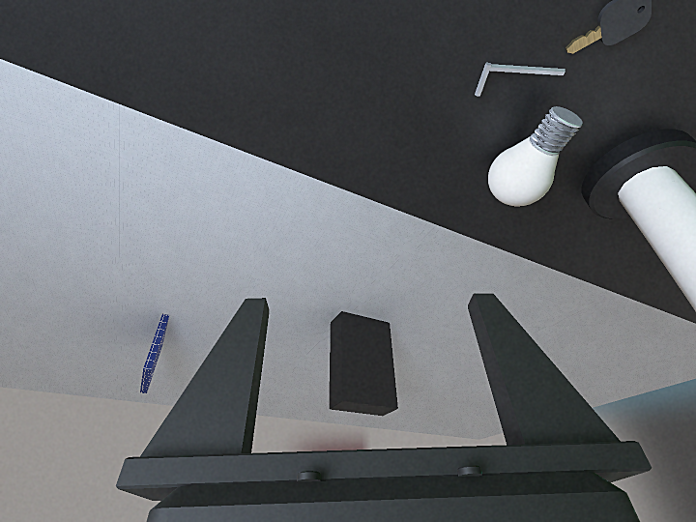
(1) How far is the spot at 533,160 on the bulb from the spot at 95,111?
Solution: 1474 mm.
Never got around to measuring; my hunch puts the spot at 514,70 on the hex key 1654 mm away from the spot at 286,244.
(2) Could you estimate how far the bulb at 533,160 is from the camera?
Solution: 275 mm.
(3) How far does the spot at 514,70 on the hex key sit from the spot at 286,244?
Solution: 1613 mm.
